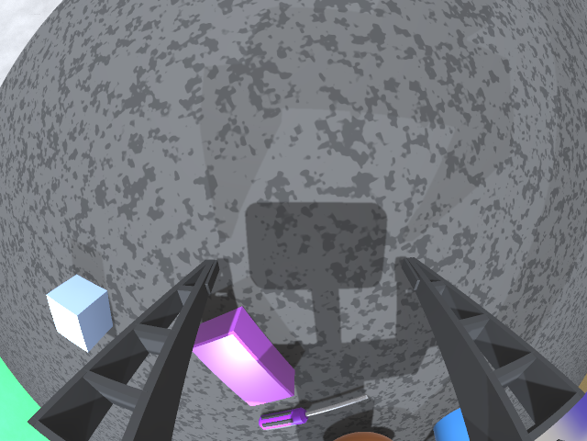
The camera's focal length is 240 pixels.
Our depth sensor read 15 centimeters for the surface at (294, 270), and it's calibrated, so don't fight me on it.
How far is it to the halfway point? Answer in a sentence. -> Going by the figure you gave, it's 7.5 centimeters.
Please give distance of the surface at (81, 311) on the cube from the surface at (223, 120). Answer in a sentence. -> The Euclidean distance from the surface at (81, 311) on the cube to the surface at (223, 120) measures 17.2 centimeters.
